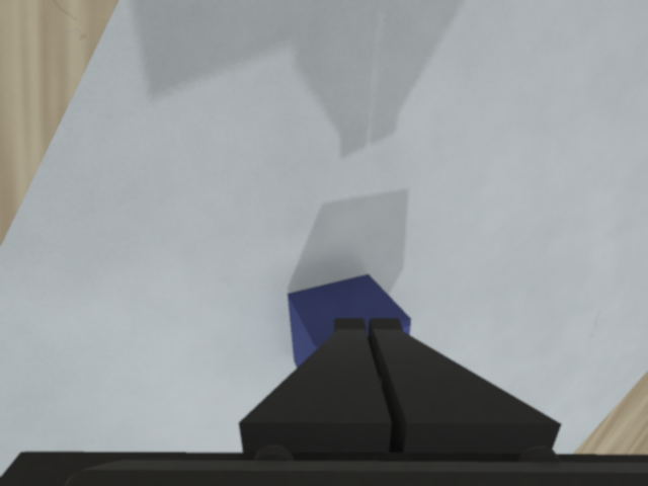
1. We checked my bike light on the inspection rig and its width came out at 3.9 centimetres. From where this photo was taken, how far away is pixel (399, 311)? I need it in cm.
approximately 12 centimetres
